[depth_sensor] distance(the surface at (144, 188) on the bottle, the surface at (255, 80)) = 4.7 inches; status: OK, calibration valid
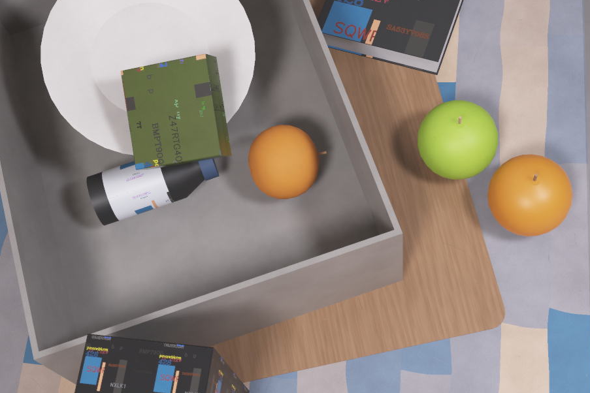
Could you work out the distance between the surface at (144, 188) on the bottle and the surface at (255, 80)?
4.7 inches

